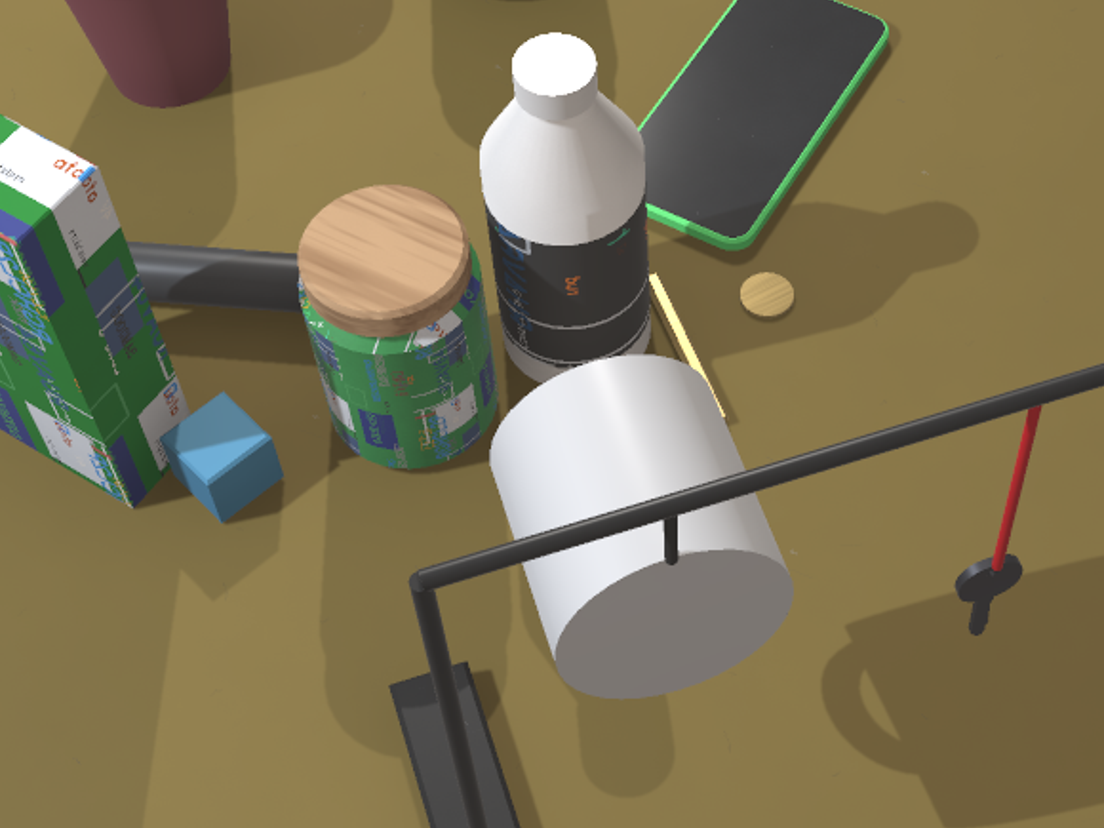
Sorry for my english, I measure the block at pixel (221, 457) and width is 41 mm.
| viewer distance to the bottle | 858 mm |
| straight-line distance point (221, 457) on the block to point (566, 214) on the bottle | 190 mm |
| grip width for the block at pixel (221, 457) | 41 mm |
